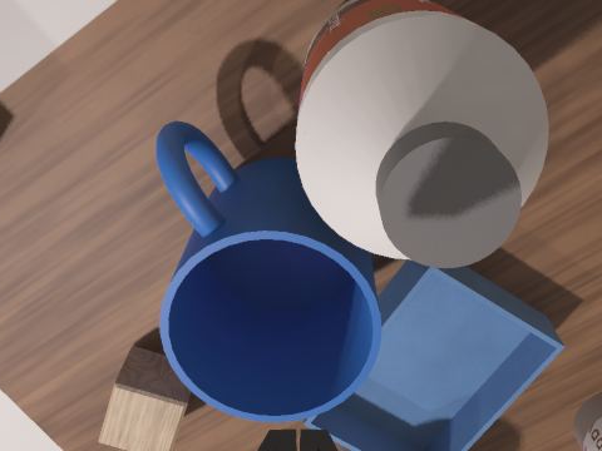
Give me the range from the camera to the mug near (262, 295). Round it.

0.32 metres

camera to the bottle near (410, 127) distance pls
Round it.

0.16 metres

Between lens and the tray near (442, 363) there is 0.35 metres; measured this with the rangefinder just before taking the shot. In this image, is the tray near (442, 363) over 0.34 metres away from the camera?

yes

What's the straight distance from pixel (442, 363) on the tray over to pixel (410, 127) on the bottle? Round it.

0.21 metres

